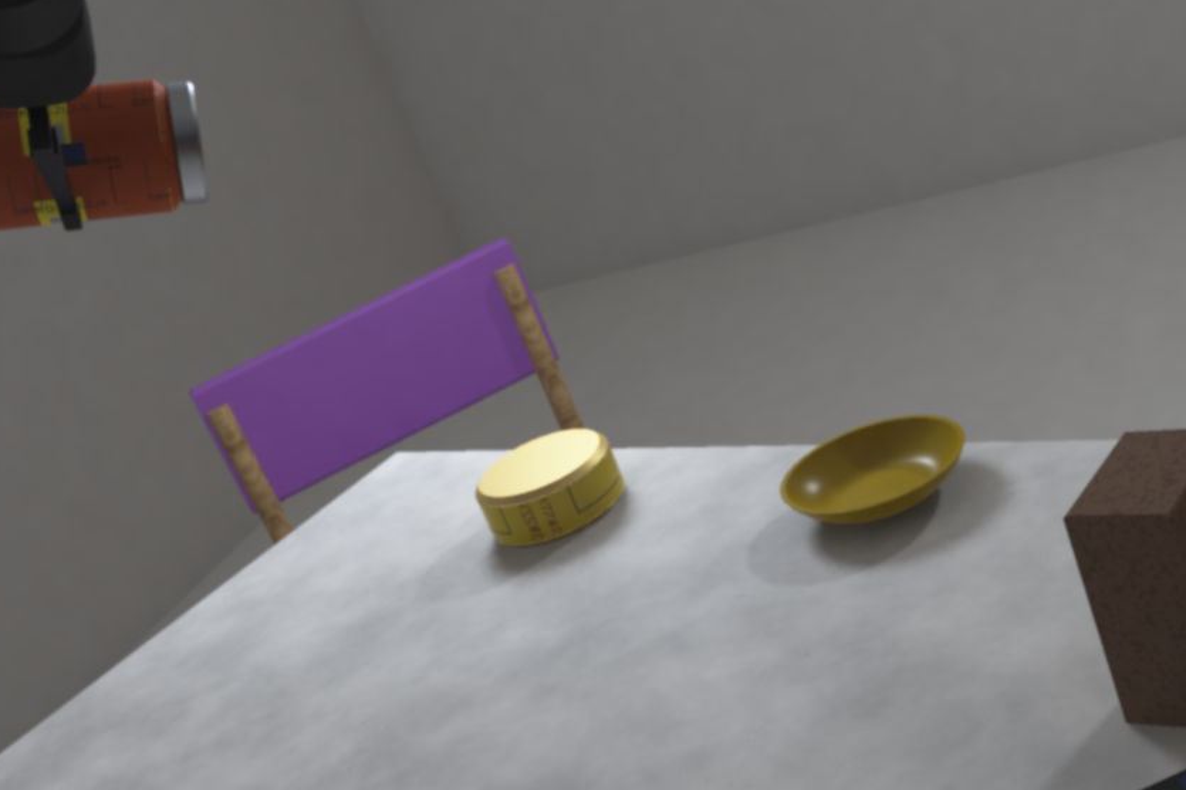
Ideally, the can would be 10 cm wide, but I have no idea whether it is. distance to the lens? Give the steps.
Physical span ≈ 8.1 cm
Edges: (486, 518), (614, 459)
Span in pixels = √((614 - 486)² + (518 - 459)²) = 141 px
Focal length ≈ 1690 px
Depth = focal length · physical span / span in pixels = 1690 · 8.1 / 141 = 97.1 cm
